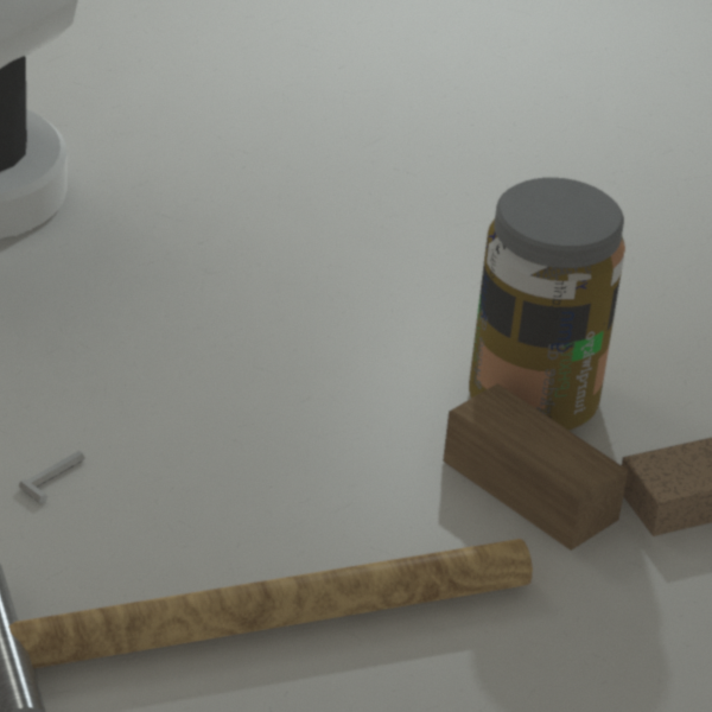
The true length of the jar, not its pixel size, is 0.13 m.
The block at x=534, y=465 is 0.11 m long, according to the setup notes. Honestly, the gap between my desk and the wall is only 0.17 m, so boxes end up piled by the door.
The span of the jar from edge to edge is 0.07 m.
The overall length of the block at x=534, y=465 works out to 0.11 m.
